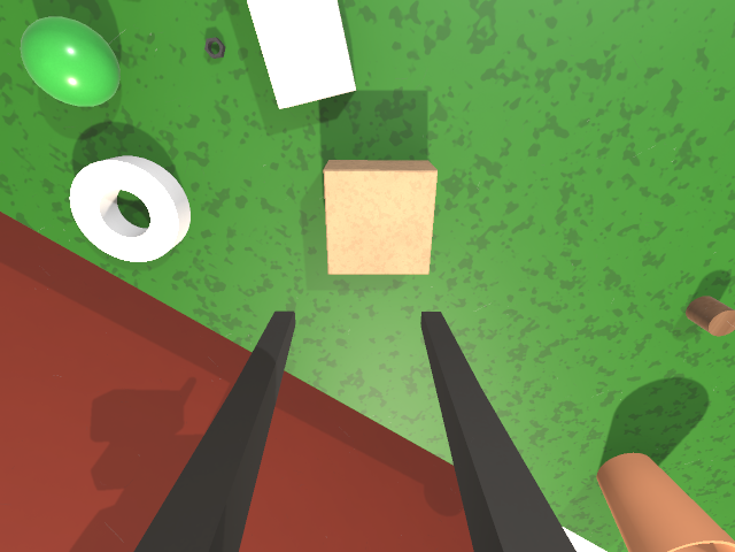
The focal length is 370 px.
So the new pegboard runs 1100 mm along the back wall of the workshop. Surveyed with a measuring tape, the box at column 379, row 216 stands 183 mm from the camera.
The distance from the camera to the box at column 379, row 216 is 183 mm.
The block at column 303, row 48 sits 162 mm from the camera.
